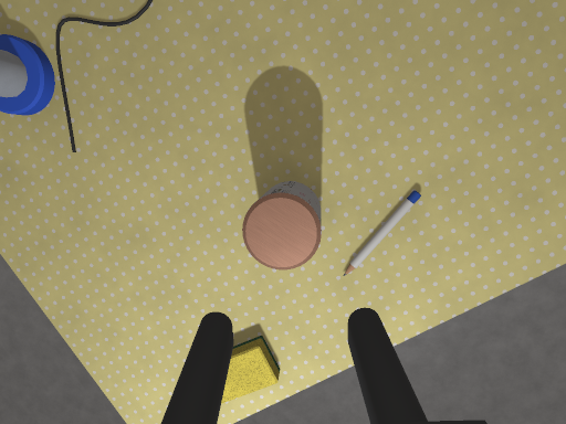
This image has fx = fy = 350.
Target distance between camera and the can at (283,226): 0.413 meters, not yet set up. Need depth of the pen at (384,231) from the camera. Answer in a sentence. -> The distance between the lens and the pen at (384,231) is 0.412 meters.
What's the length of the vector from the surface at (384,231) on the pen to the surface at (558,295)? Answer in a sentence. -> A straight line from the surface at (384,231) on the pen to the surface at (558,295) would be 1.149 meters long.
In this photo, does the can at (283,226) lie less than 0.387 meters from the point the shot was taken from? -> yes
